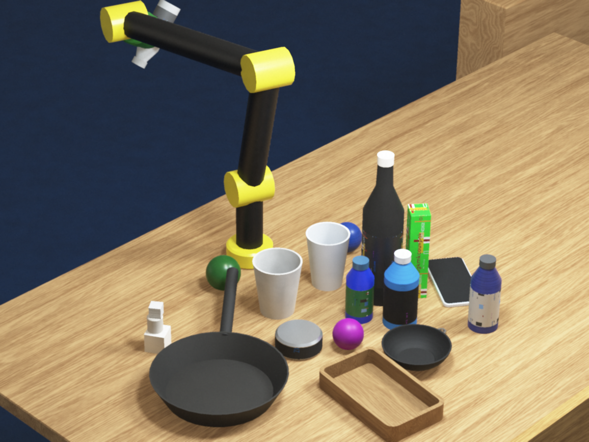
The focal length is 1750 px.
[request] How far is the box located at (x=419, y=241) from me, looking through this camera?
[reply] About 3.21 metres
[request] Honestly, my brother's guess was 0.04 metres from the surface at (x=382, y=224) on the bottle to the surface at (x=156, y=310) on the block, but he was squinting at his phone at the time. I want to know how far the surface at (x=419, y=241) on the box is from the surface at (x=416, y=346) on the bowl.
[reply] About 0.2 metres
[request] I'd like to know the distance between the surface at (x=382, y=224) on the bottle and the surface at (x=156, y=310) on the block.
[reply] About 0.44 metres
